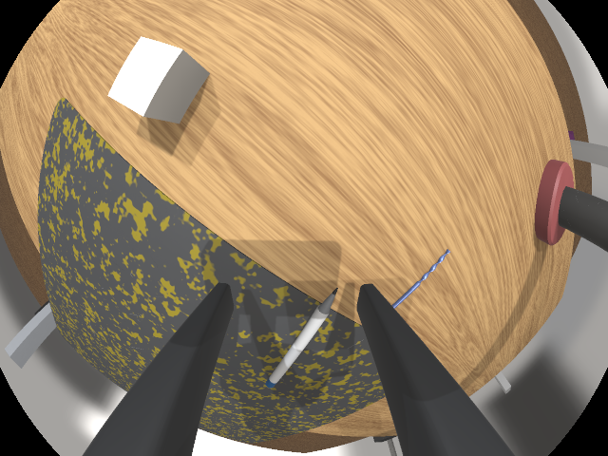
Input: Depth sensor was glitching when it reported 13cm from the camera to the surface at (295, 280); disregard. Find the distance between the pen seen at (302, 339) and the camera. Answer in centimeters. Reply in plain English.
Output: I'd say 12cm.
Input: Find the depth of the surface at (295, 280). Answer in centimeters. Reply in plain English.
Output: Its depth is about 11.4cm.
